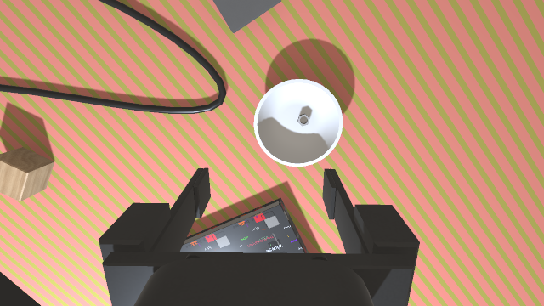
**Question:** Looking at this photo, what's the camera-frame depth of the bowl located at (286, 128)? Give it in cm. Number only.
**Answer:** 27.1

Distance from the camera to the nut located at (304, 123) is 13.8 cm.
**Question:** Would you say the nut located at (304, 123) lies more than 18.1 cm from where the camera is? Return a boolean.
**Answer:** false

